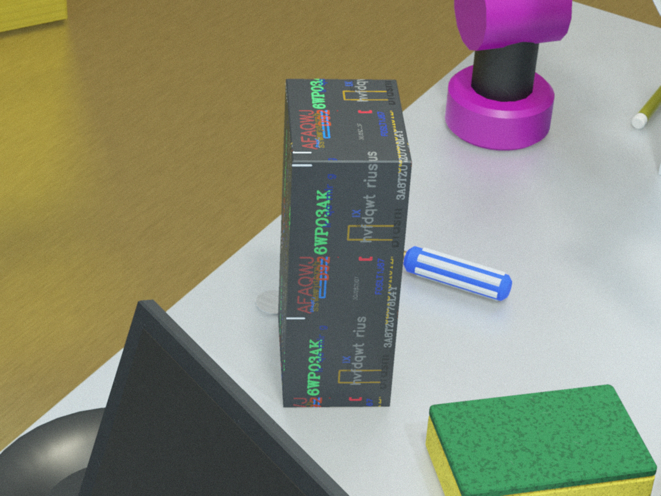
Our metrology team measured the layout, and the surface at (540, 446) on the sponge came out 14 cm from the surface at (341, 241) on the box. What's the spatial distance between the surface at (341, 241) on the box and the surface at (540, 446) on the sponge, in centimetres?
14 cm.

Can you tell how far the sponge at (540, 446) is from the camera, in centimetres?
76.4 cm.

